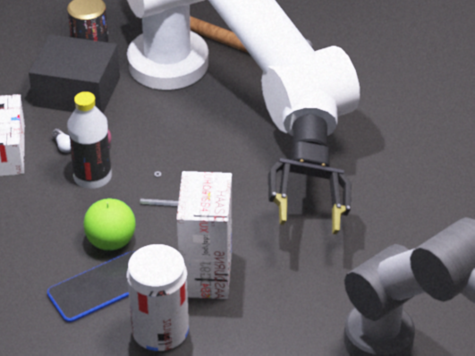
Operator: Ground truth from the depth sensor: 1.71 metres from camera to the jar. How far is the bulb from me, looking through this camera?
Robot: 2.08 metres from the camera.
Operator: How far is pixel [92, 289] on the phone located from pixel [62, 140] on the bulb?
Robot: Straight line: 0.31 metres.
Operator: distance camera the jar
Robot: That's given as 1.71 metres.
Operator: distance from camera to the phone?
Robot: Depth: 1.87 metres.
